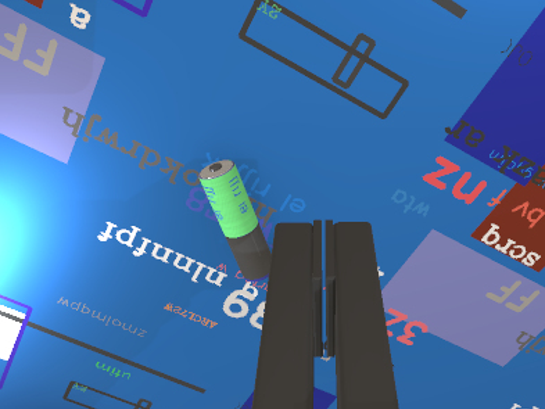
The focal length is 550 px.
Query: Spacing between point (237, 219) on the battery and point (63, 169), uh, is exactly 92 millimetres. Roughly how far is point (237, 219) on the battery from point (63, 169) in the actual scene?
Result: 92 millimetres
